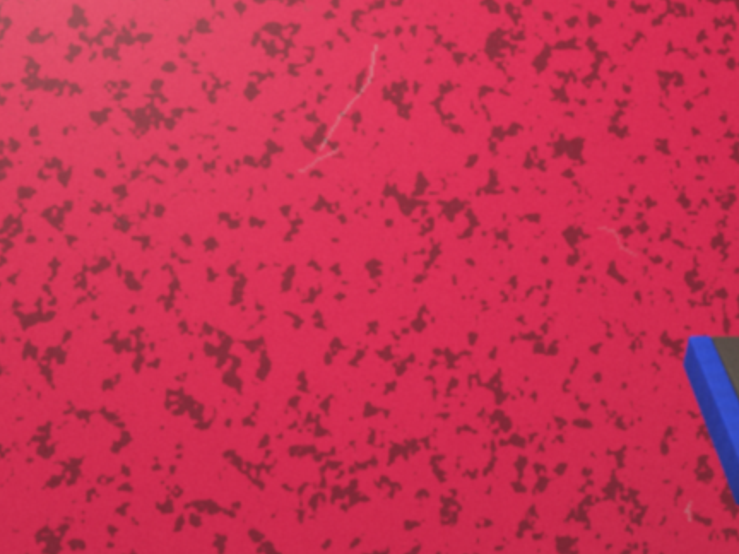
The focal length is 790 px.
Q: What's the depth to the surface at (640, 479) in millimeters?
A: About 181 mm
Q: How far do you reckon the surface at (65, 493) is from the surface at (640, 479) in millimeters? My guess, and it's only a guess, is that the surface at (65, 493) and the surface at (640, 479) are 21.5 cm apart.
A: About 126 mm
